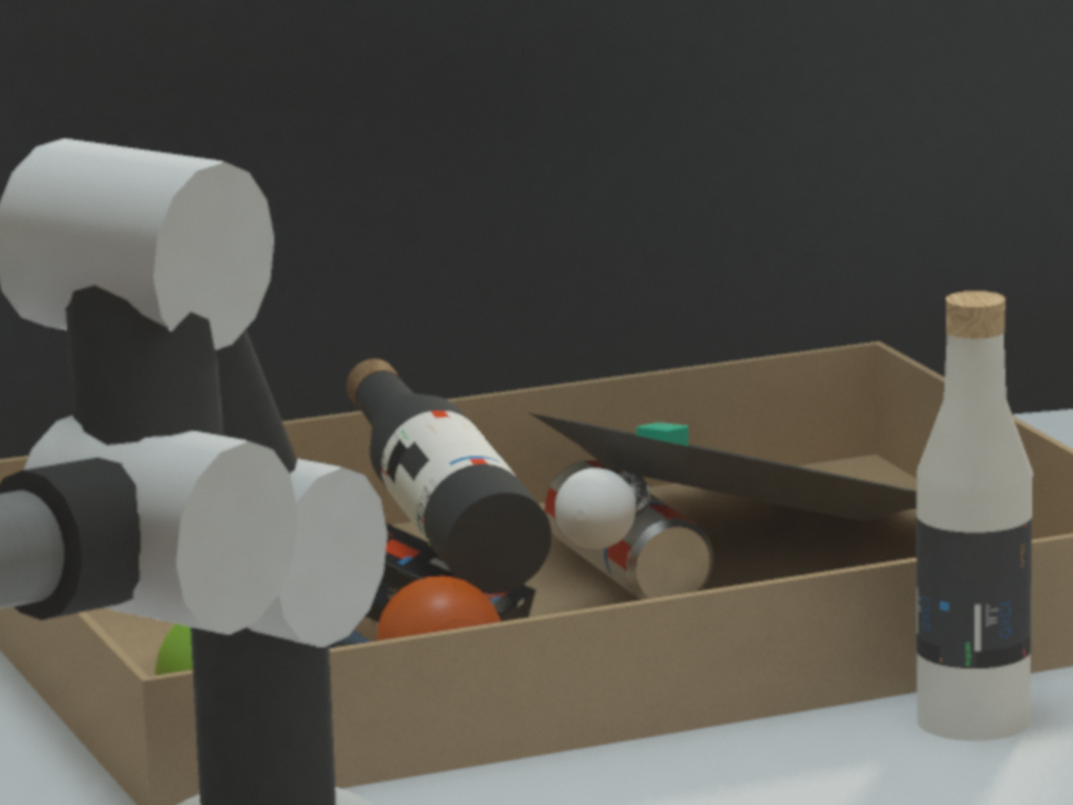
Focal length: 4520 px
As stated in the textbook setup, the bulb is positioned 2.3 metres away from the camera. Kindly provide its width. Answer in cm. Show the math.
Depth = 230.0 cm (given)
Edge pixels: (555, 504), (639, 514)
Size in the image = sqrt((639 - 555)^2 + (514 - 504)^2) = 85 px
Actual size = depth * size in the image / focal length = 230.0 * 85 / 4520 = 4.3 cm
